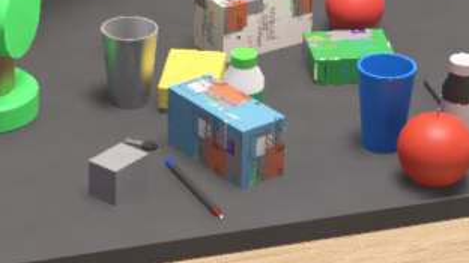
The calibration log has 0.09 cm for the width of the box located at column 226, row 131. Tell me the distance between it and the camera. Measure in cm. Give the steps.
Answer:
0.09 cm can't be right, so I'll go by the picture.
Actual size ≈ 9.0 cm
Endpoints: (206, 165), (246, 95)
Size in the image = √((246 − 206)² + (165 − 95)²) = 81 px
Focal length ≈ 2070 px
Depth = focal length × actual size ÷ size in the image = 2070 × 9.0 ÷ 81 = 230.0 cm
